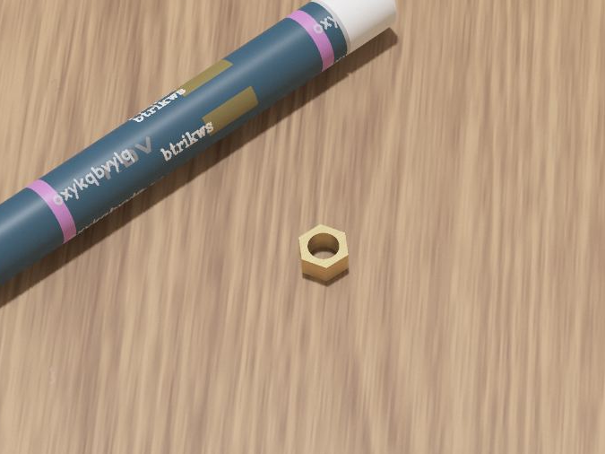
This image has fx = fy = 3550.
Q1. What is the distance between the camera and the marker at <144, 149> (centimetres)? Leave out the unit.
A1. 73.8

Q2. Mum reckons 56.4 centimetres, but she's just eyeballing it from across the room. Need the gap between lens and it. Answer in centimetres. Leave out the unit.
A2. 73.8

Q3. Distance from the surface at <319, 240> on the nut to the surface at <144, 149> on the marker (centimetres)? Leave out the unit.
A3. 4.1

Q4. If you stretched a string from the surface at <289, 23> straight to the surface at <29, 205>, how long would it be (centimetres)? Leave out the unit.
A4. 7.1

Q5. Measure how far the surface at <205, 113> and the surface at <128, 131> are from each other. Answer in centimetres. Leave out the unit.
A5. 1.7

